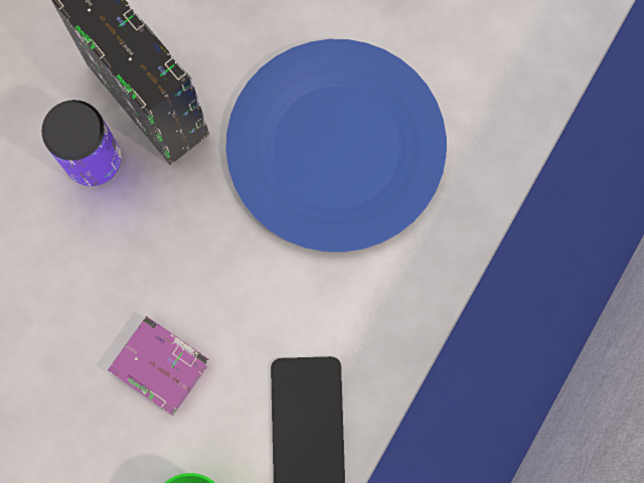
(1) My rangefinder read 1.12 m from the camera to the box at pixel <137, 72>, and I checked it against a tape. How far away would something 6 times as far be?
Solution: That would be 6.72 m.
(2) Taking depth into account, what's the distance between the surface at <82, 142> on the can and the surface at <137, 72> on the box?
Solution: It comes to 0.1 m.
